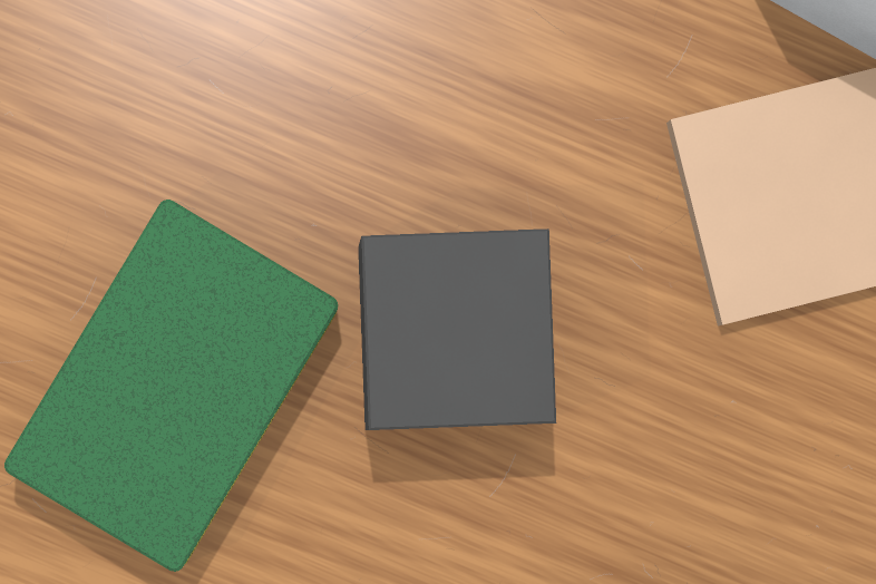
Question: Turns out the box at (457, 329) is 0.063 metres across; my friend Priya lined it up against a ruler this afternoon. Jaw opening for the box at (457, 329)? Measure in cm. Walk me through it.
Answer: Real span ≈ 6.3 cm (given)
There's nothing to calculate: the width is 6.3 cm.
